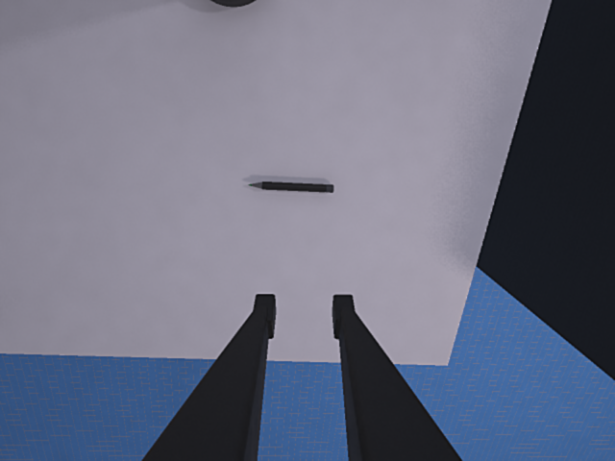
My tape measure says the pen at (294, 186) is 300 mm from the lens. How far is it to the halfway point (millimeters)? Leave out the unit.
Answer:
150
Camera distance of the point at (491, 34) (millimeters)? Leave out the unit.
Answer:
273
